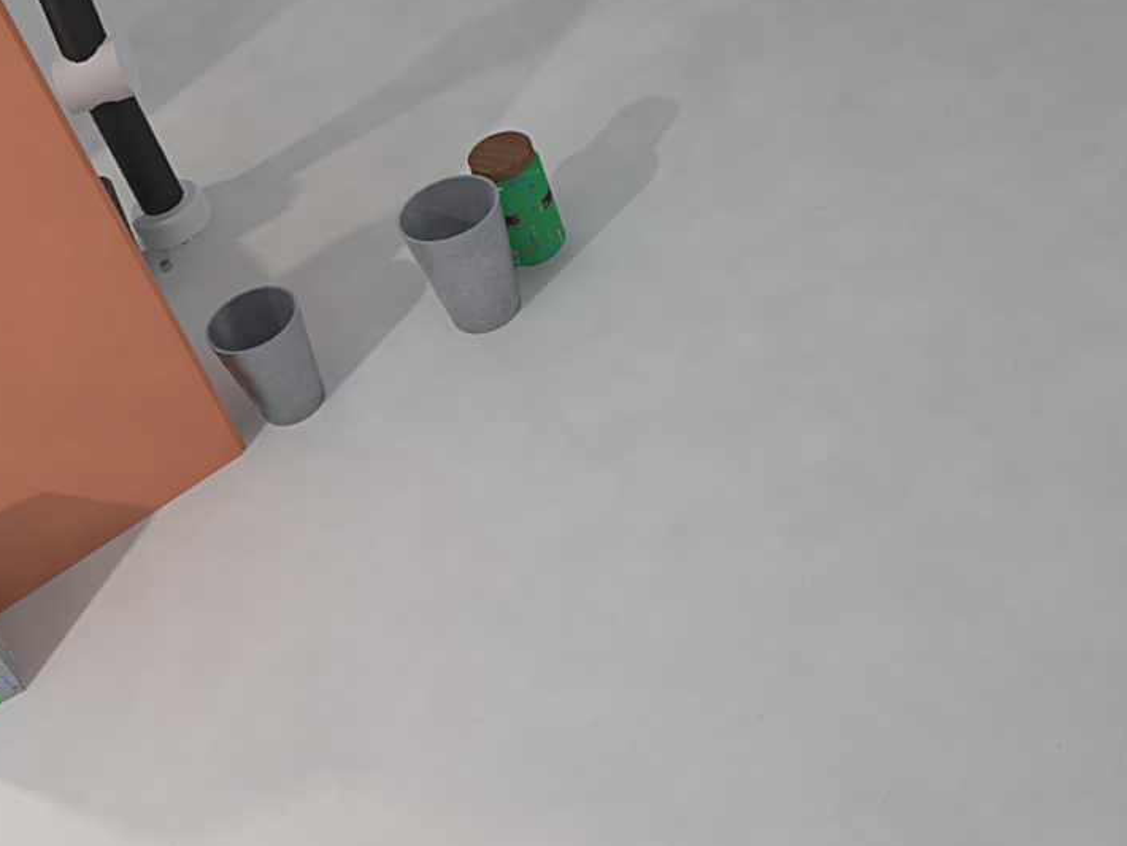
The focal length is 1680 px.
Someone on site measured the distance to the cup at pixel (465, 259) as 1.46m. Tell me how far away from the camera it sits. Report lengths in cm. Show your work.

Distance = 146.0 cm (your figure)
Answer: 146.0 cm
